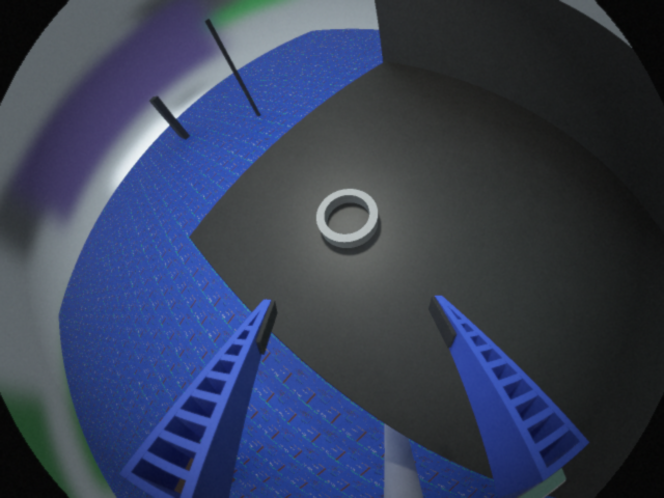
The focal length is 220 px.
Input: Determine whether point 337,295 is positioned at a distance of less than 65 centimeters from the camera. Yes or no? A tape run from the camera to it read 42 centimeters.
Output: yes
